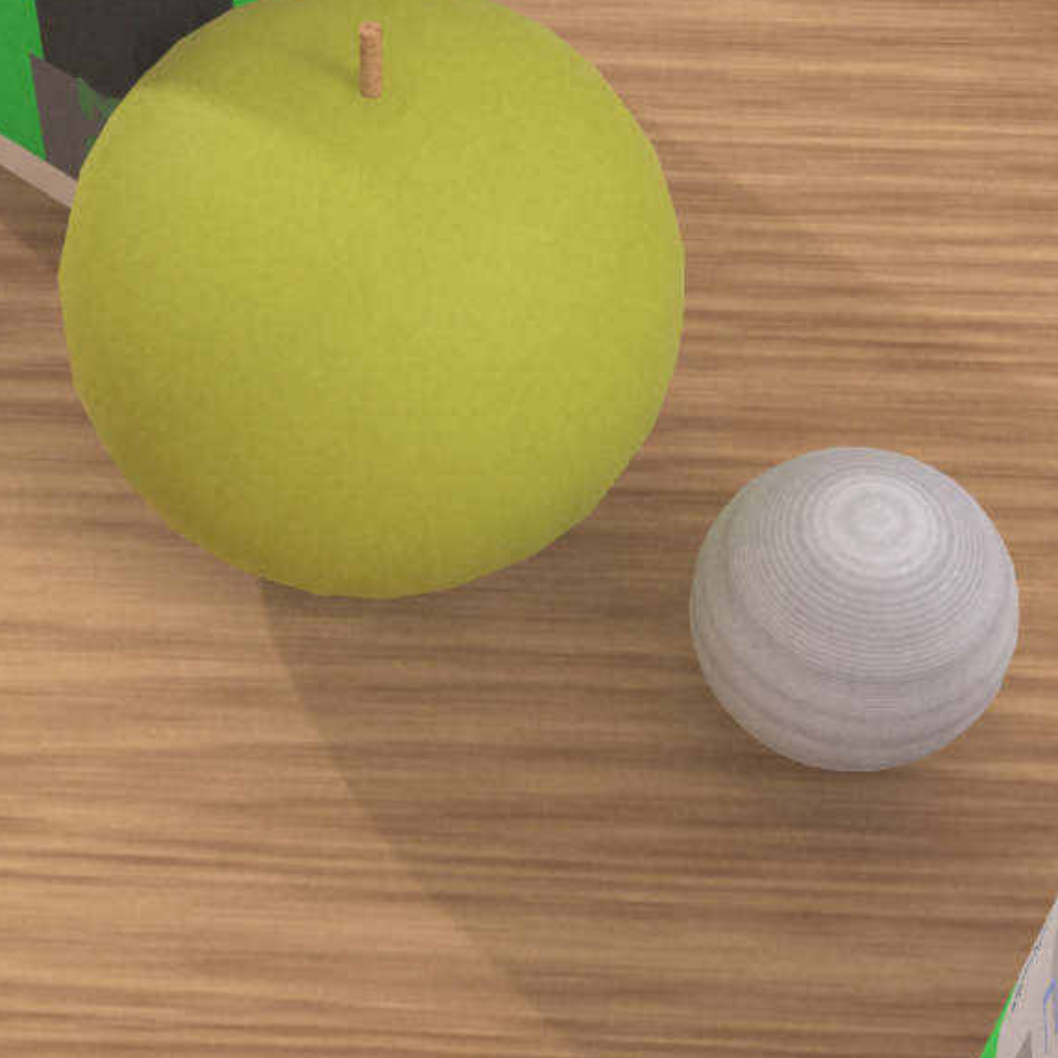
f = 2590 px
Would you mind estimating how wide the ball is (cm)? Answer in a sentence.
The ball measures 3.9 centimetres across.
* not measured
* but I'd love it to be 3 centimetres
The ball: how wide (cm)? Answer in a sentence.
The ball has a width of 3.9 centimetres.
